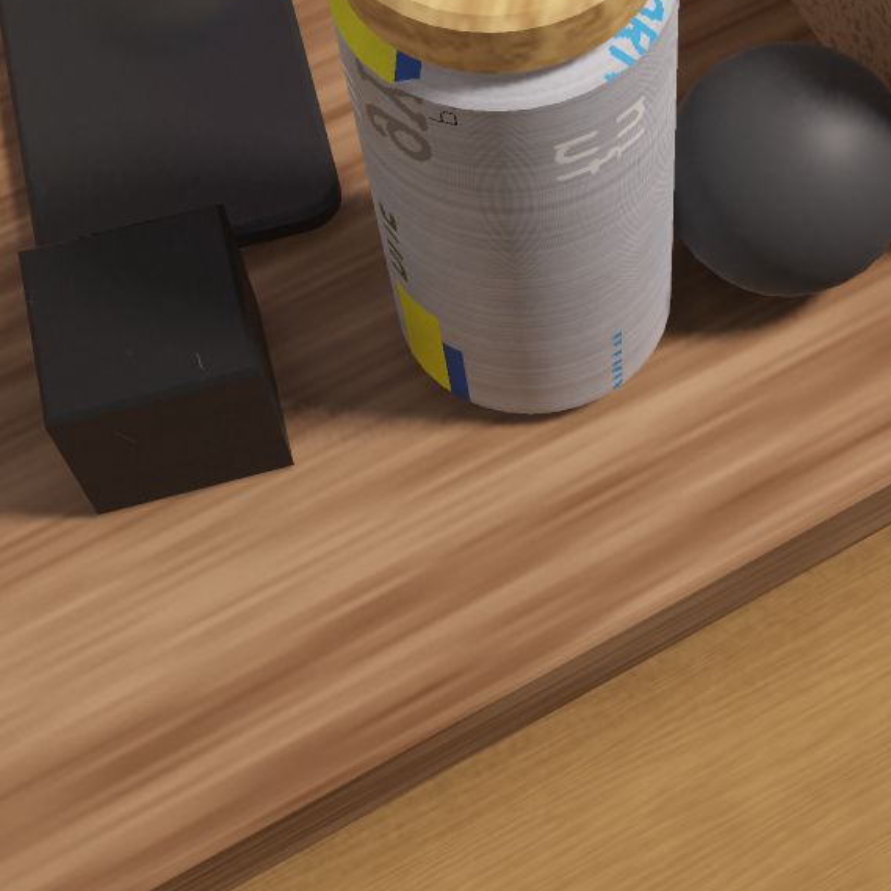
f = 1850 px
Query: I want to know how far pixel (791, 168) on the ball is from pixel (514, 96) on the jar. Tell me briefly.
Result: Just about 0.092 m.
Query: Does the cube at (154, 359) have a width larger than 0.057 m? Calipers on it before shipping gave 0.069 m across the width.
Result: Yes
